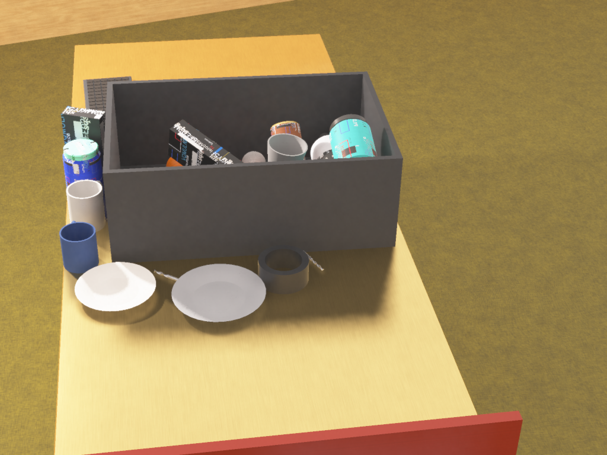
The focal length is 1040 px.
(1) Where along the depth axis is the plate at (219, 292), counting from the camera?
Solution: ~2.07 metres
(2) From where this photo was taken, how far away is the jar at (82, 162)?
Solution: ~2.27 metres
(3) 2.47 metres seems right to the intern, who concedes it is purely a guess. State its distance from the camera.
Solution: ~2.27 metres
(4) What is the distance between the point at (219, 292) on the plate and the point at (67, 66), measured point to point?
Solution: ~3.11 metres
